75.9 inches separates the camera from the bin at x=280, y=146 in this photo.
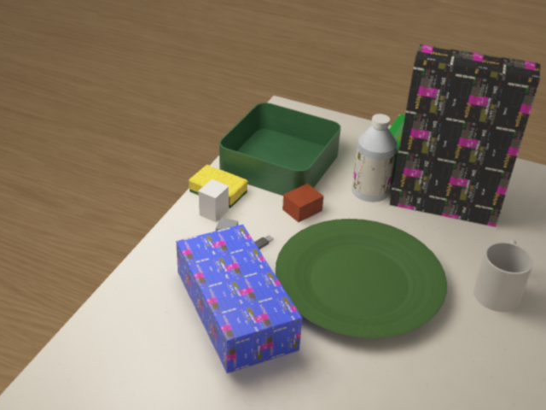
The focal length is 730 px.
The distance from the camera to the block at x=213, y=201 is 64.7 inches.
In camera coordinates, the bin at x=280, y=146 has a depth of 75.9 inches.
